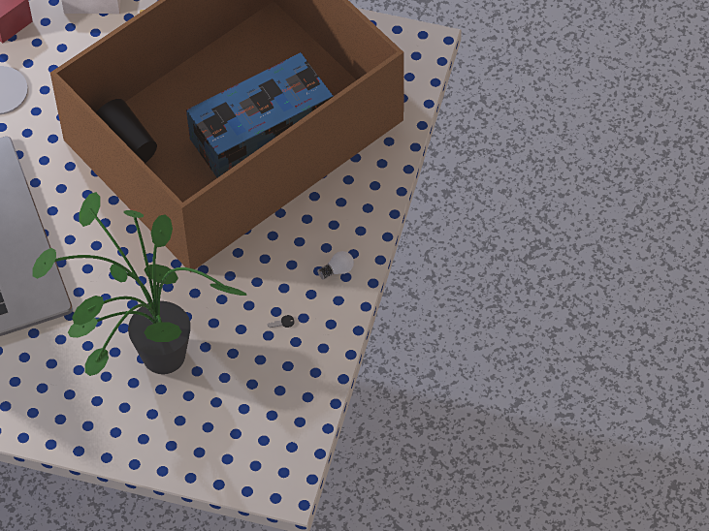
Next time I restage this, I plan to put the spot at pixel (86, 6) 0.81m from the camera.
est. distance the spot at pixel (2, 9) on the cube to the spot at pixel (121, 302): 0.52m
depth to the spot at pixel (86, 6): 3.78m
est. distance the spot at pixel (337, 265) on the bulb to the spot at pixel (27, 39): 0.63m
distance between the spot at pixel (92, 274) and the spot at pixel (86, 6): 0.46m
